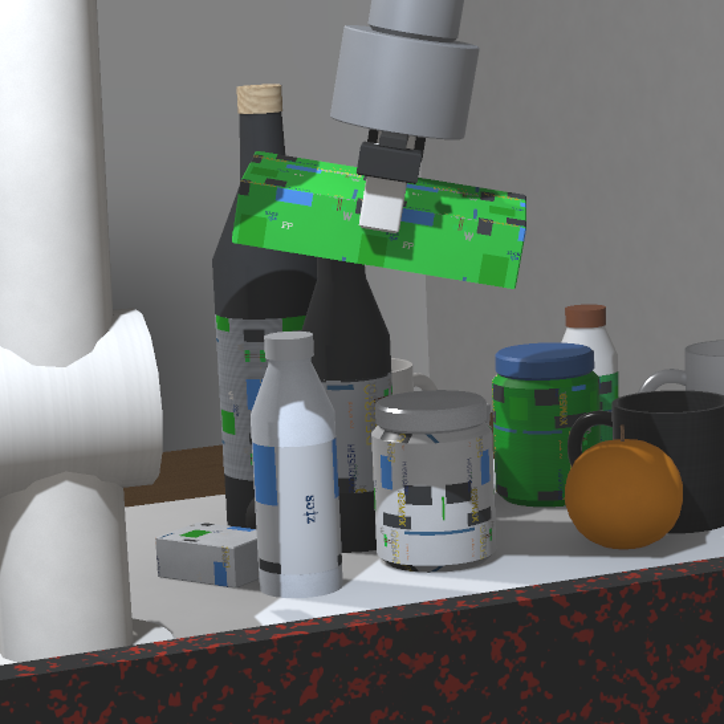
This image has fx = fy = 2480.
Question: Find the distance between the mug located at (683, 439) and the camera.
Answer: The camera is separated from the mug located at (683, 439) by 1627 millimetres.

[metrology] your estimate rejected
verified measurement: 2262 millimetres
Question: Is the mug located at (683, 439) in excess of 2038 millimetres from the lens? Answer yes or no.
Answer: yes

